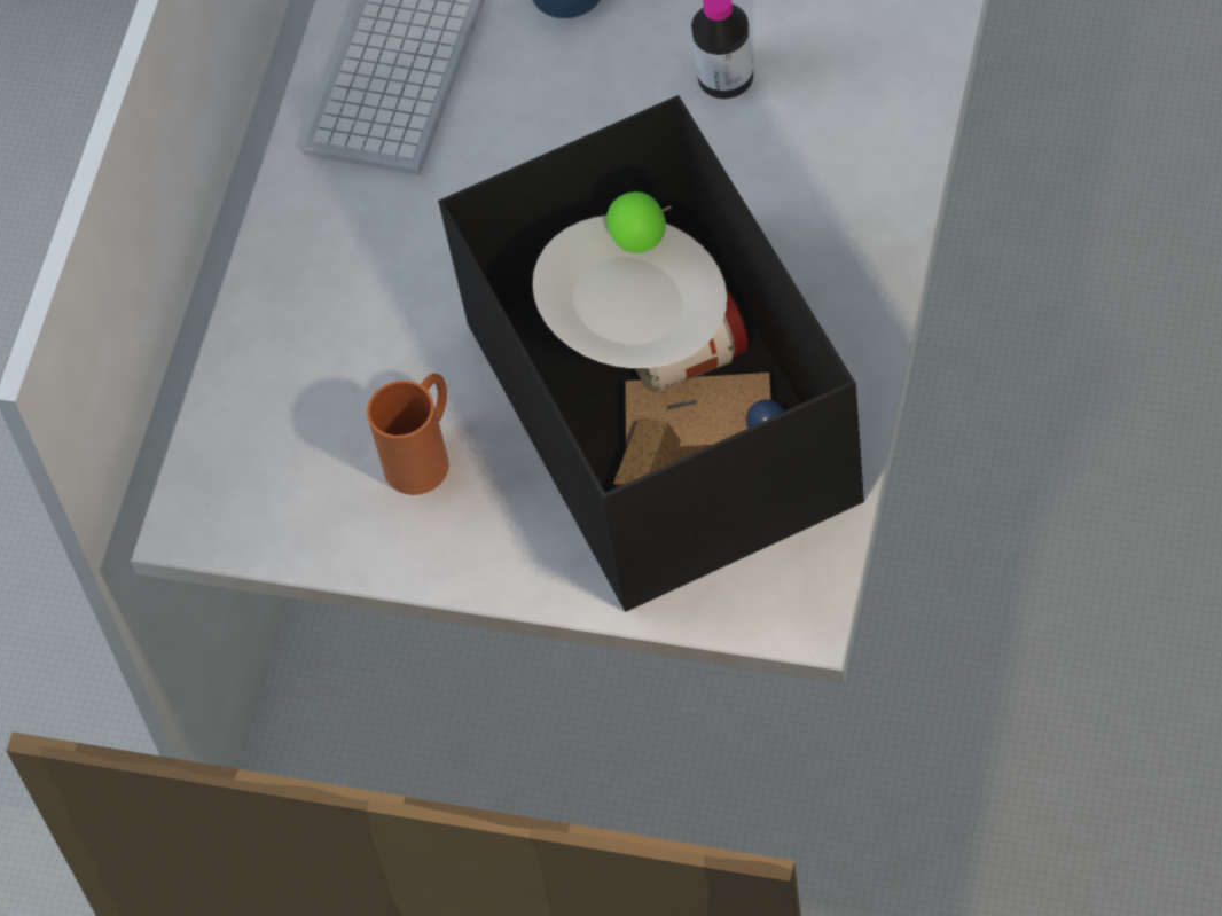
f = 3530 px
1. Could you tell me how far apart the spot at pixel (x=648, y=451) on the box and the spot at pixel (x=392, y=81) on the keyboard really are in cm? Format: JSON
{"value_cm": 60}
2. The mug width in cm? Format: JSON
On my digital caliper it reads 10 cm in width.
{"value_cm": 10}
